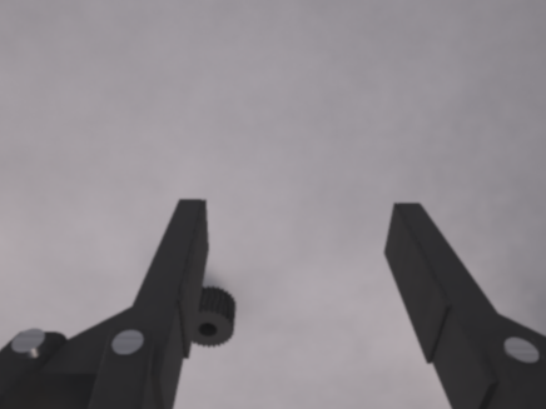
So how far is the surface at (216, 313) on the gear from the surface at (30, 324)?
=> About 137 millimetres, straight-line.
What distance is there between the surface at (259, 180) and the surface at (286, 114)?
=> Around 40 millimetres.
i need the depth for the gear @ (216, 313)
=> The camera is 252 millimetres from the gear @ (216, 313).
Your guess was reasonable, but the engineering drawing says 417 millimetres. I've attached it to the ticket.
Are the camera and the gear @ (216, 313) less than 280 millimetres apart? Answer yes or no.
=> No.
